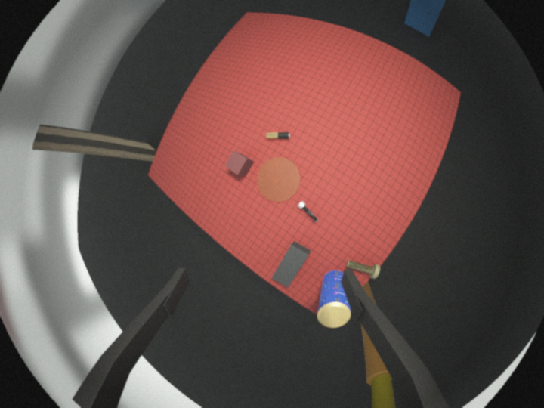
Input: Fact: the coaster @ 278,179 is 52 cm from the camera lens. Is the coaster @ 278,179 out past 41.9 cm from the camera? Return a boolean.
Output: true
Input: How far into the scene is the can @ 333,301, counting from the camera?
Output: roughly 32.3 cm
